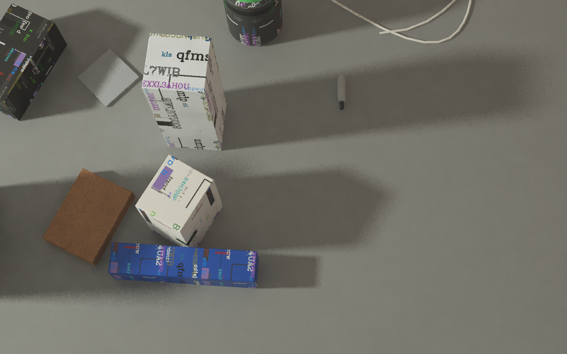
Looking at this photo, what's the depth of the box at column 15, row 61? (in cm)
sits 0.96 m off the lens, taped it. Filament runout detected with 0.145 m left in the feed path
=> 96 cm
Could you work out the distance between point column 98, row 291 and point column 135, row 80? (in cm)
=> Around 22.6 cm
